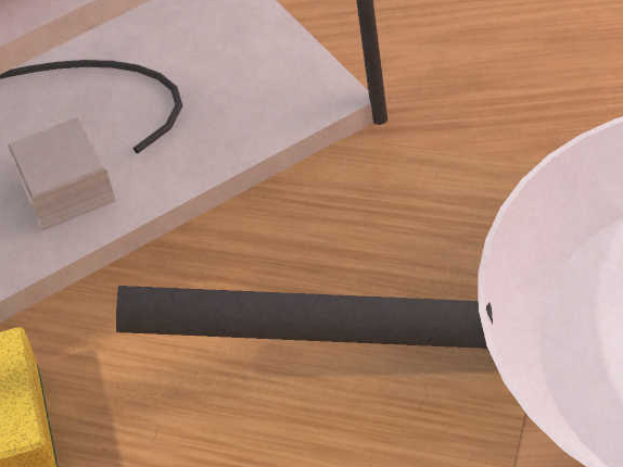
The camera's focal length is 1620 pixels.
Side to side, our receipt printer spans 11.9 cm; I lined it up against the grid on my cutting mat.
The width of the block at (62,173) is 4.3 cm.
